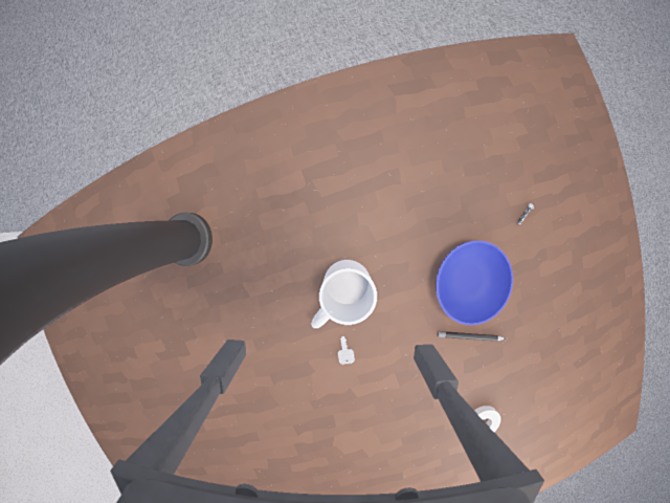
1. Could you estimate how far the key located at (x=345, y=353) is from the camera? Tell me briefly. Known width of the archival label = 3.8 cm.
About 52.6 cm.
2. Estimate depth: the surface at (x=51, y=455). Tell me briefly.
Estimated at 42.1 cm.
